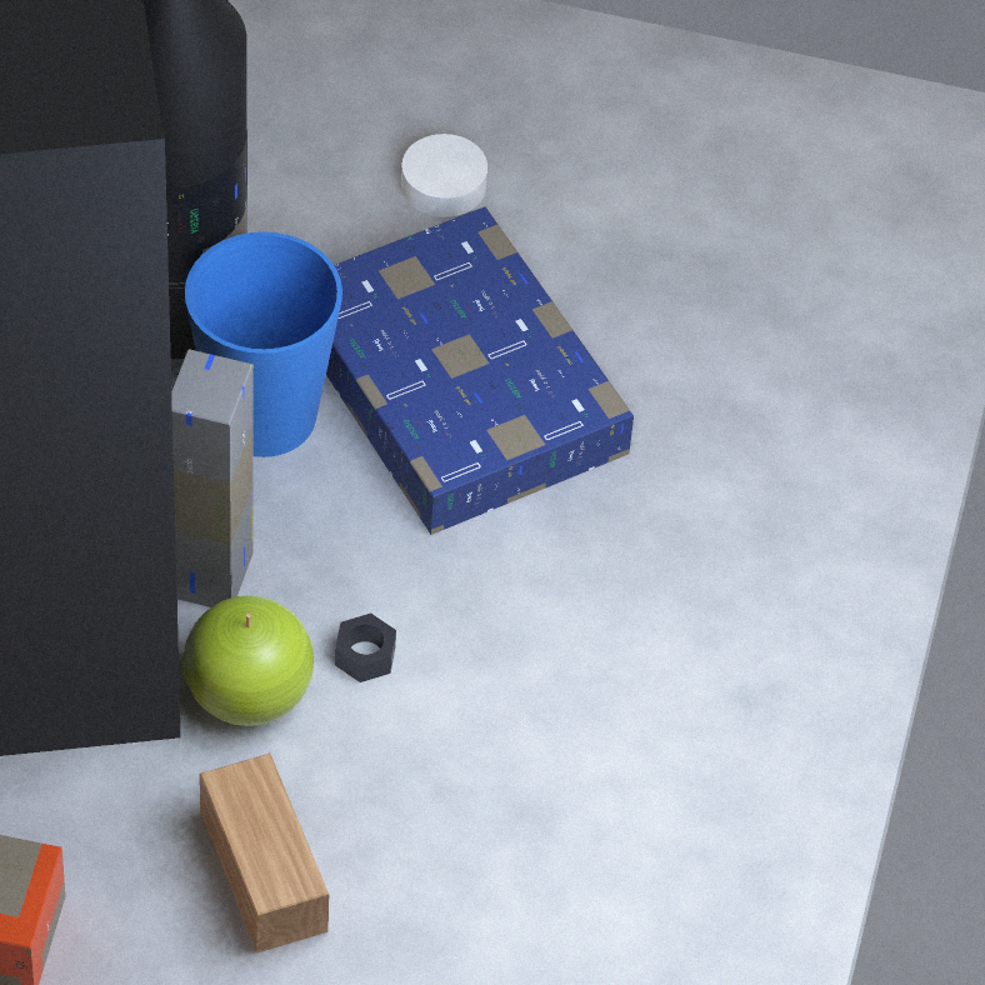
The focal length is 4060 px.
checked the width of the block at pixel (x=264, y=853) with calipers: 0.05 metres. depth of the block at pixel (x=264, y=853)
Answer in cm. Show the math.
True span ≈ 5.0 cm, as given
Edges: (224, 868), (304, 836)
Span in the image = √((304 - 224)² + (868 - 836)²) = 86 px
Depth = focal length × true span / span in the image = 4060 × 5.0 / 86 = 236.0 cm
